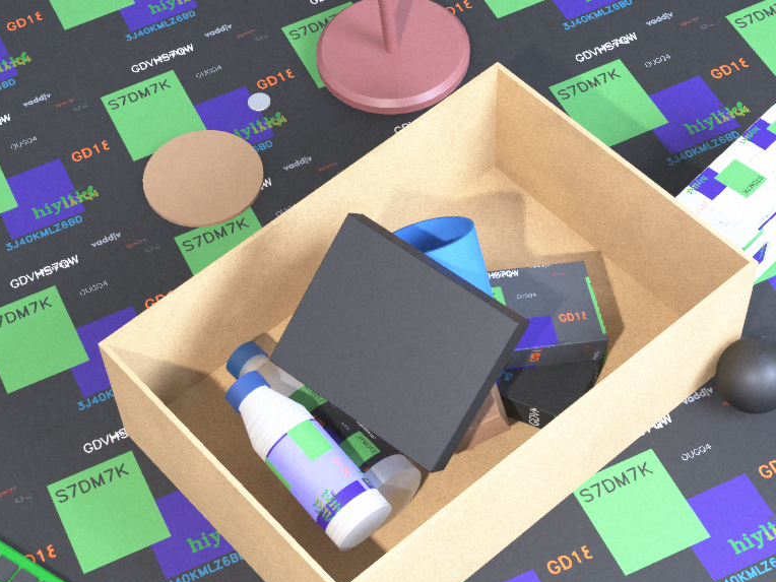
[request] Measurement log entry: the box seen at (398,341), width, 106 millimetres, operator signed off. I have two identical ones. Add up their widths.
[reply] 212 millimetres
